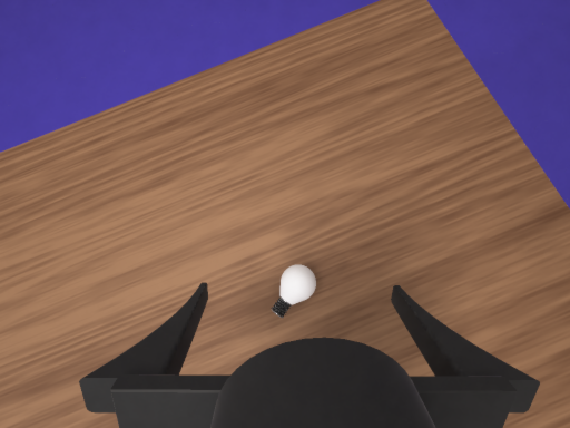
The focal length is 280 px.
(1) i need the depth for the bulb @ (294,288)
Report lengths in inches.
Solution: 7.9
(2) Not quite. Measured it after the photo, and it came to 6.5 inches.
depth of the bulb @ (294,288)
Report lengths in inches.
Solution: 6.5
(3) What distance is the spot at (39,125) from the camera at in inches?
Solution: 34.2
